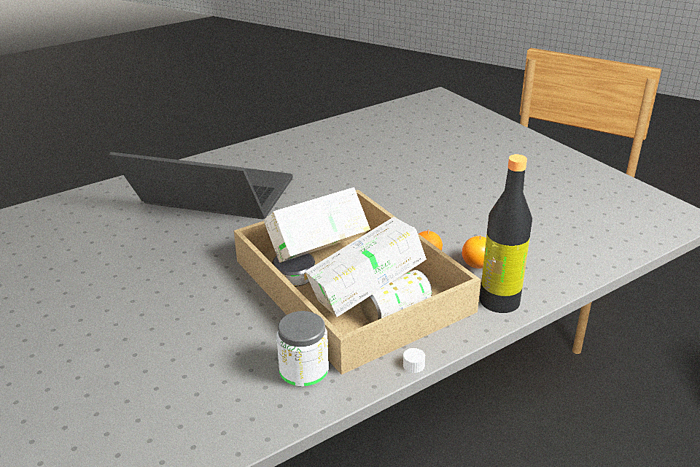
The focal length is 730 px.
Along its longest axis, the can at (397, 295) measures 0.13 metres.
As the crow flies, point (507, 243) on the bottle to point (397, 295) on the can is 0.21 metres.
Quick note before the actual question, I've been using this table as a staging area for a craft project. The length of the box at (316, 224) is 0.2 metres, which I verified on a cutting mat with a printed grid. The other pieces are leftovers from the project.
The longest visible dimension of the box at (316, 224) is 0.2 metres.
